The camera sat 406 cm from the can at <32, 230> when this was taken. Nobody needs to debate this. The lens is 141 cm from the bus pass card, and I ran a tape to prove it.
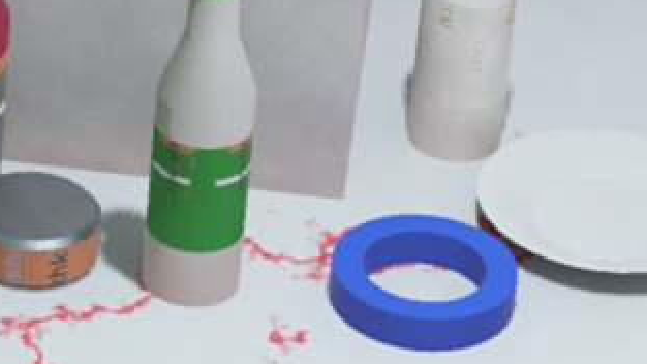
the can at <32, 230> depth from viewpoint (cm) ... 406
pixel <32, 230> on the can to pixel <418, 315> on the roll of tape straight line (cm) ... 27
